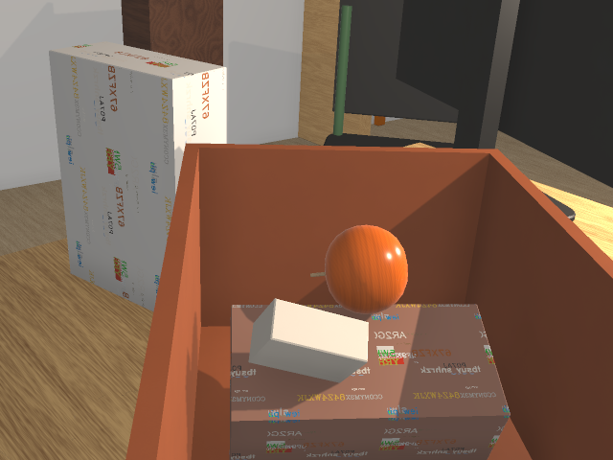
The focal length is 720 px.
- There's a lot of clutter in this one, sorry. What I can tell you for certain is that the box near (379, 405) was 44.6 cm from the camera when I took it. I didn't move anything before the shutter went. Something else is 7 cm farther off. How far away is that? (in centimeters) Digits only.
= 51.6
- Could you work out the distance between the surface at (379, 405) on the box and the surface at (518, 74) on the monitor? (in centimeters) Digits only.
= 54.3
